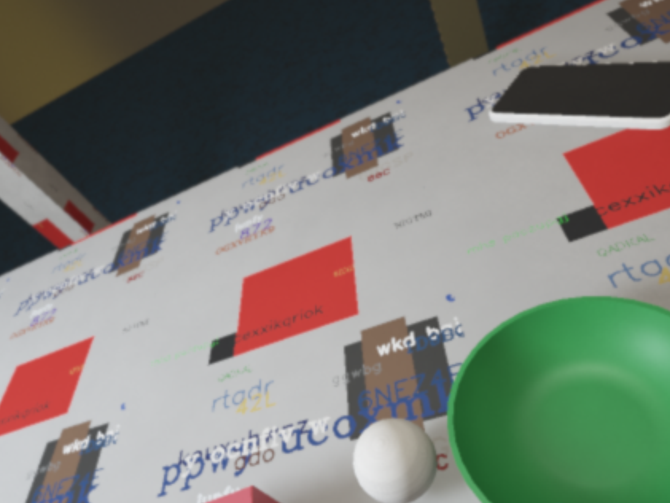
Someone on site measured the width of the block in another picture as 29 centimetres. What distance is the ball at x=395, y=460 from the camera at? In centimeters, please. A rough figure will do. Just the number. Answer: 23
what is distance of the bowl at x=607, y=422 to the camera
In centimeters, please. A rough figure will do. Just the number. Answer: 24
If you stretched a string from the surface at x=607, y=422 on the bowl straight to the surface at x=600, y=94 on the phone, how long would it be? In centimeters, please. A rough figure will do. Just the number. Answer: 27
